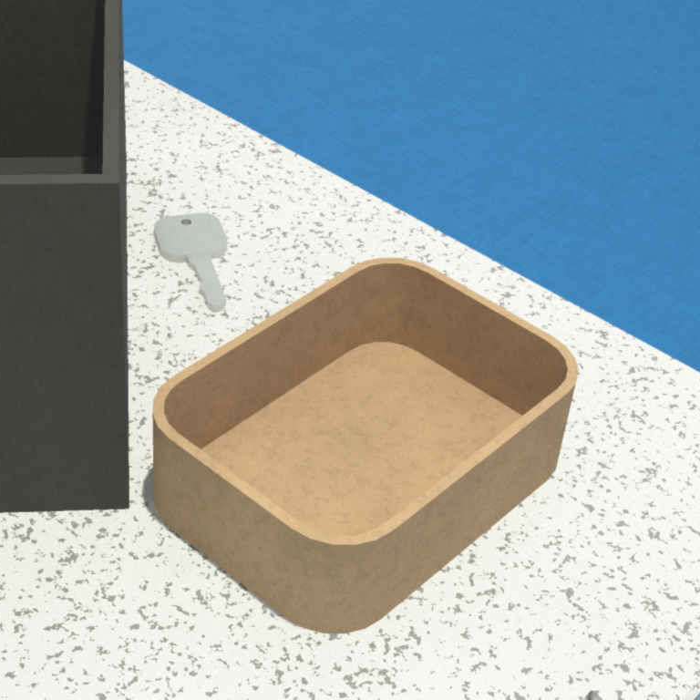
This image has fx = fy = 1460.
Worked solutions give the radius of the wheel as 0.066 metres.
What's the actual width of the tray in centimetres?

12.6 cm

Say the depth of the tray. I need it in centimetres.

47.4 cm

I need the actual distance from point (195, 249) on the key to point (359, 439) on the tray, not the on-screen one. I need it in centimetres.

11.6 cm

